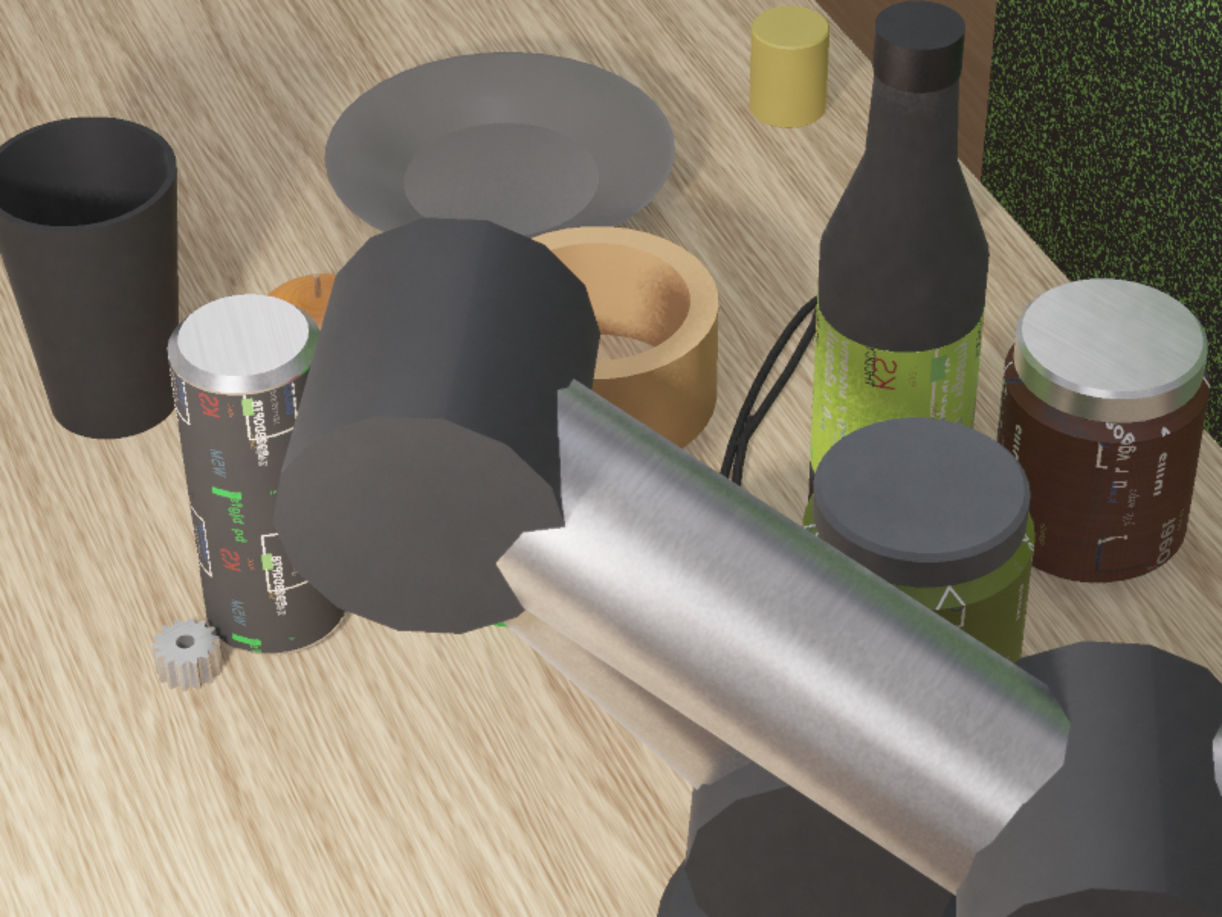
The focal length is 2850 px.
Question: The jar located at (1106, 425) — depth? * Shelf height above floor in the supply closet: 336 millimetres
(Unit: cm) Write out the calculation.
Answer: Real span: about 7.3 cm
Edge pixels: (999, 419), (1200, 442)
Span in the image = sqrt((1200 - 999)^2 + (442 - 419)^2) = 202 px
Distance from the camera = focal length * real span / span in the image = 2850 * 7.3 / 202 = 103.0 cm
